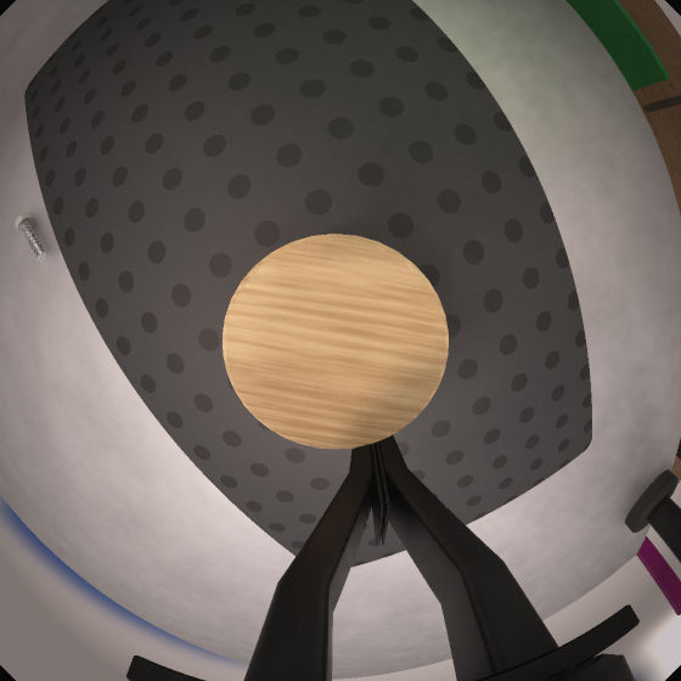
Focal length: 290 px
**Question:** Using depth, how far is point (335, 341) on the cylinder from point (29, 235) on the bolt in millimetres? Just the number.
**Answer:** 180

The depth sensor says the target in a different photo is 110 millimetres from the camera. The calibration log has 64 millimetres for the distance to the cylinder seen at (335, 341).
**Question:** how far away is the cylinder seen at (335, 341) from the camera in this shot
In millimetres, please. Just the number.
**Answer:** 64

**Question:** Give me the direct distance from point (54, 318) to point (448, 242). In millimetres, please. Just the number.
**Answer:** 206

